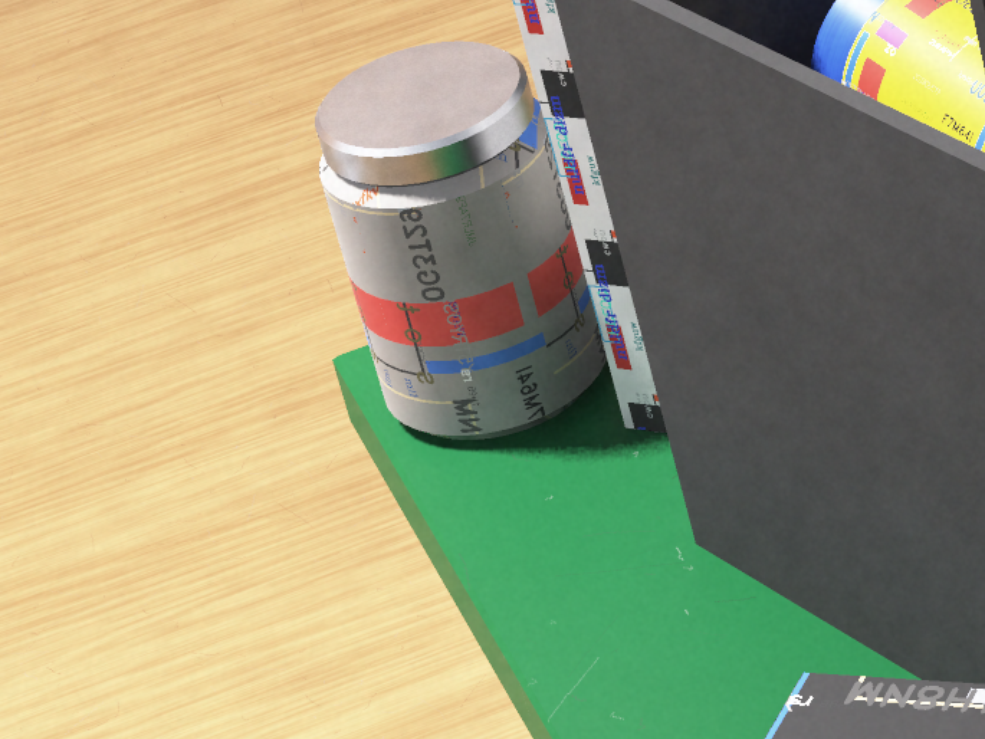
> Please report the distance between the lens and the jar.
~180 centimeters.
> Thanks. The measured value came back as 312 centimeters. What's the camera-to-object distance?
312 centimeters.
